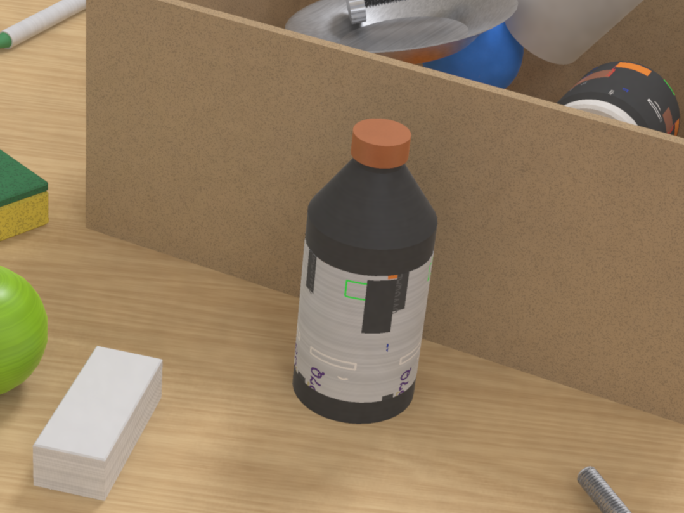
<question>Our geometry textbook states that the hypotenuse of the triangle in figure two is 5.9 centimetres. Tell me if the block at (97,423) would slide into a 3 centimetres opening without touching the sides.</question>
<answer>Nope</answer>
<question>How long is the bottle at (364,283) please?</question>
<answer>17 centimetres</answer>
